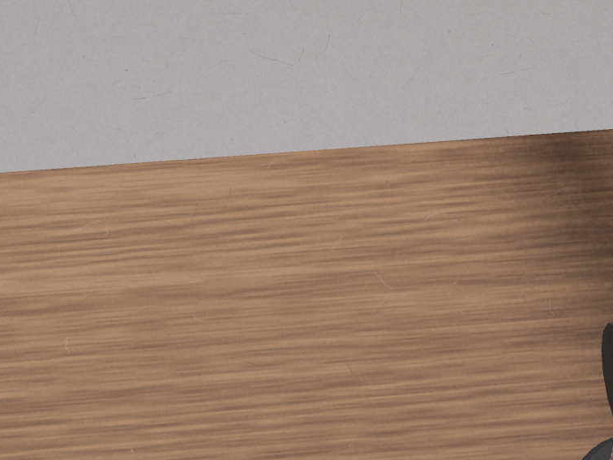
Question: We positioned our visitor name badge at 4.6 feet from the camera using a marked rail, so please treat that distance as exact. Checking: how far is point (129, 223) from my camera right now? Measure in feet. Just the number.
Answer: 6.3

